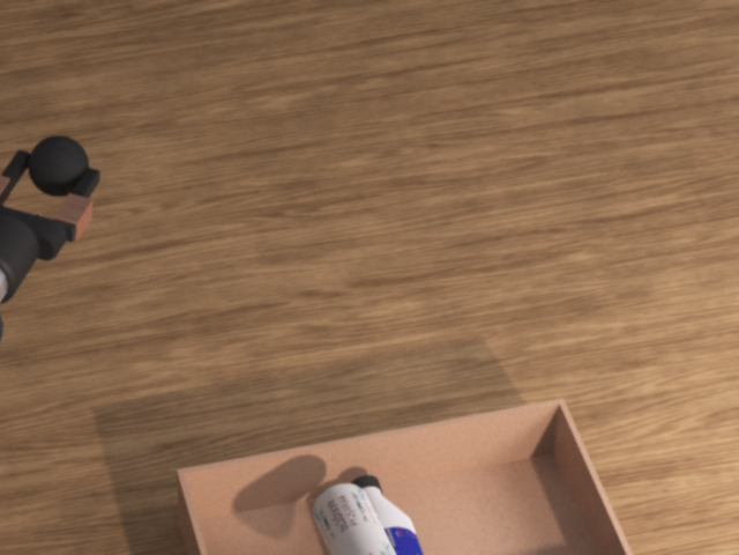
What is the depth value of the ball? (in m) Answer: About 2.26m
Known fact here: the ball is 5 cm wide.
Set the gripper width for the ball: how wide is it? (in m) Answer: 0.05m
